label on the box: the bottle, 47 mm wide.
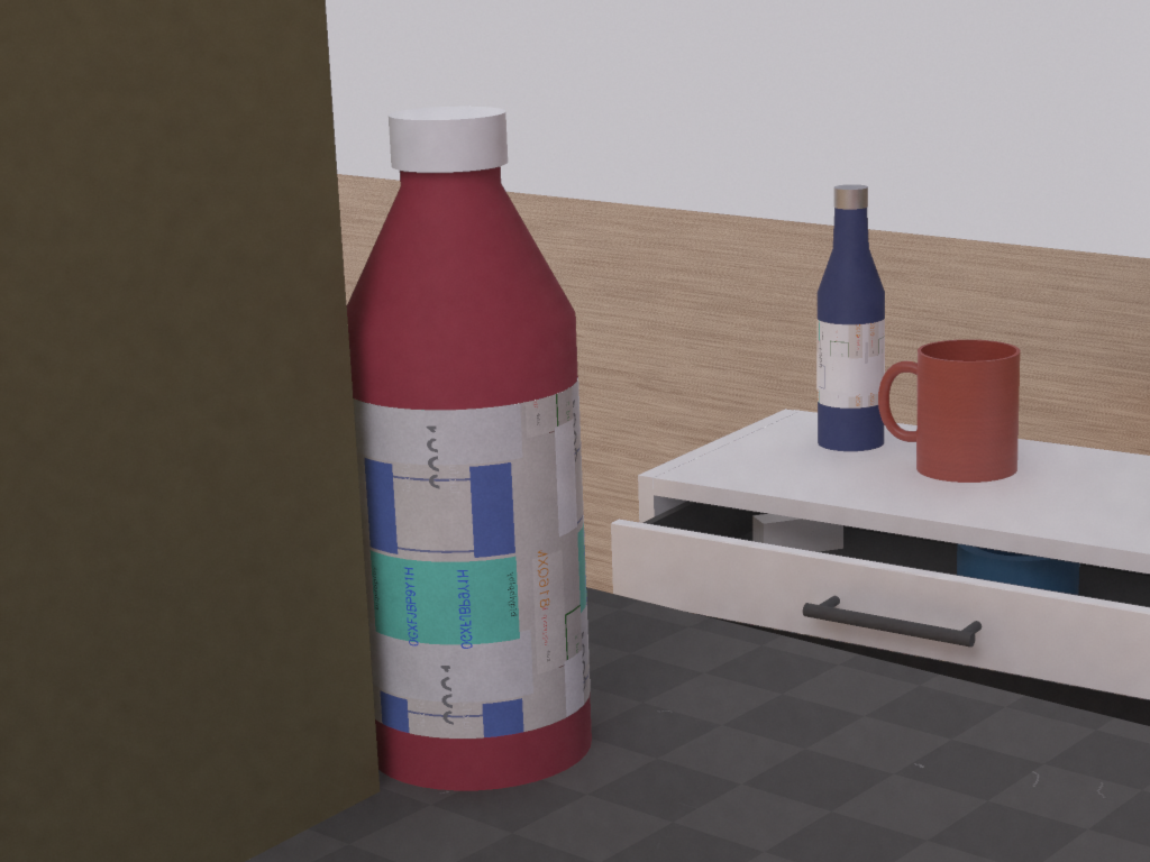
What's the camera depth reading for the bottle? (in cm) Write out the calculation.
True size ~ 4.7 cm (as stated)
Edge pixels: (357, 455), (579, 440)
Apparent size = sqrt((579 - 357)**2 + (455 - 440)**2) = 223 px
Focal length ~ 2170 px
Depth = focal length * true size / apparent size = 2170 * 4.7 / 223 = 45.7 cm
